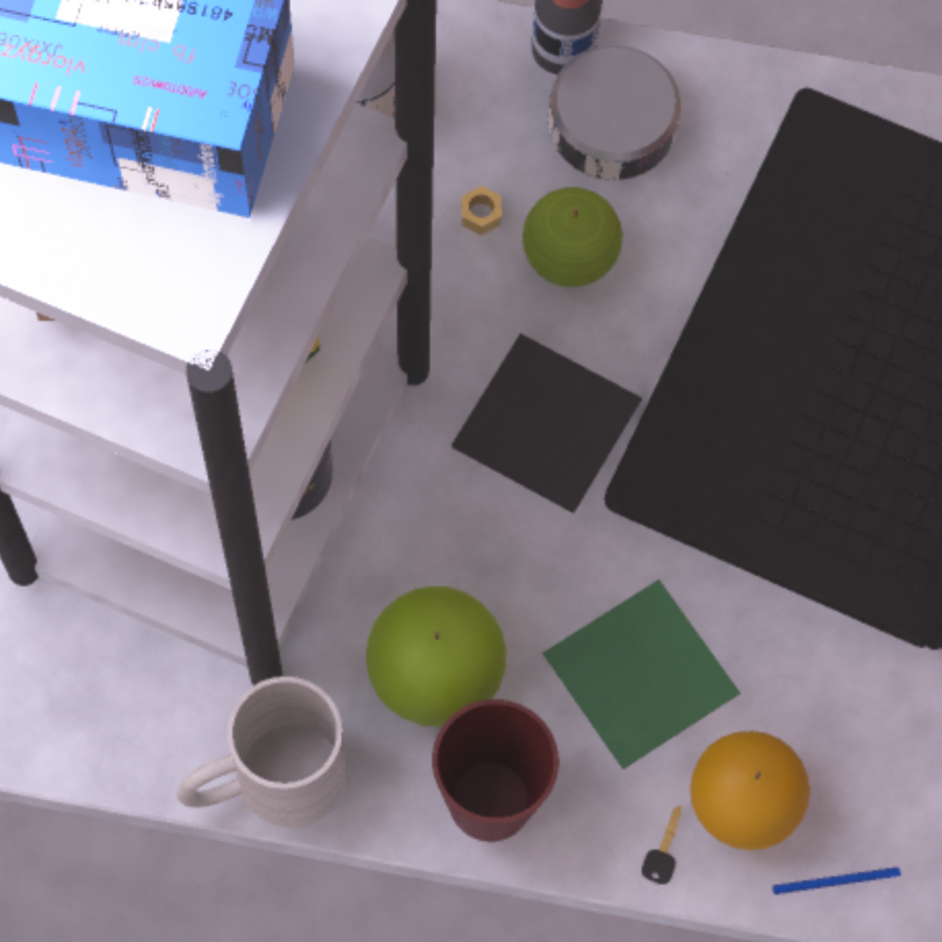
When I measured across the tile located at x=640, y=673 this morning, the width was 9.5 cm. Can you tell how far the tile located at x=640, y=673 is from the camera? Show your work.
Actual size ≈ 9.5 cm (from the question)
Opposite edges: (584, 711), (698, 635)
Size in the image = √((698 − 584)² + (711 − 635)²) = 137 px
Focal length ≈ 2590 px
Depth = focal length × actual size / size in the image = 2590 × 9.5 / 137 = 179.6 cm
